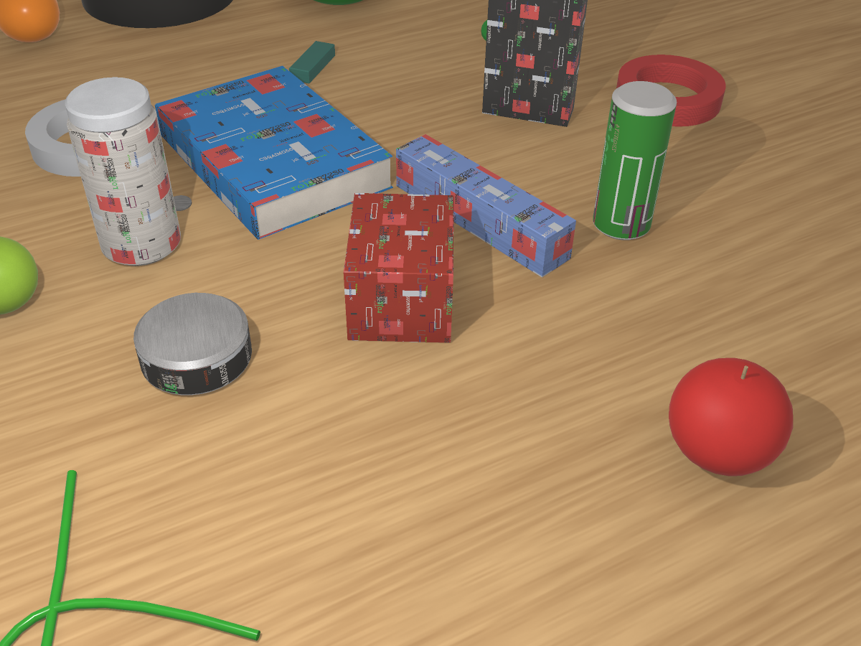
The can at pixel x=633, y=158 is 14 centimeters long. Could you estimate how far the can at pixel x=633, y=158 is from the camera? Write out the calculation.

Actual size = 14.0 cm (as stated)
Opposite edges: (616, 238), (647, 82)
Apparent size = √((647 − 616)² + (238 − 82)²) = 159 px
Focal length ≈ 960 px
Distance = focal length × actual size / apparent size = 960 × 14.0 / 159 = 84.5 cm
